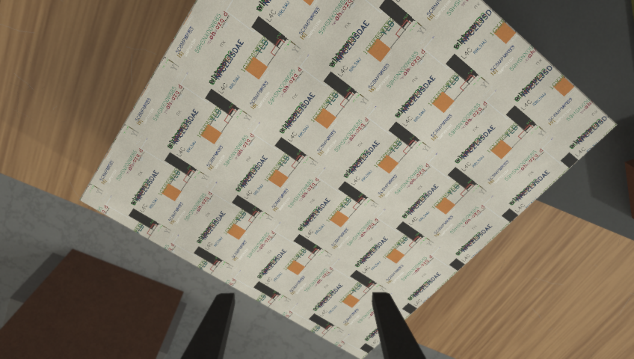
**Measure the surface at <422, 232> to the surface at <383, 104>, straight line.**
It's about 0.097 metres.

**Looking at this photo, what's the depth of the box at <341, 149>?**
Estimated at 0.278 metres.

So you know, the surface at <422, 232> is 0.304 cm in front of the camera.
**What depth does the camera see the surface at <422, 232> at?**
About 0.304 metres, going by the photo. Is 0.304 cm a typo?

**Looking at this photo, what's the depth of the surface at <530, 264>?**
Somewhere near 0.409 metres.

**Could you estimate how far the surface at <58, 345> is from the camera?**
Somewhere near 1.154 metres.

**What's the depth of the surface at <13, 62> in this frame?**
The depth is 0.33 metres.

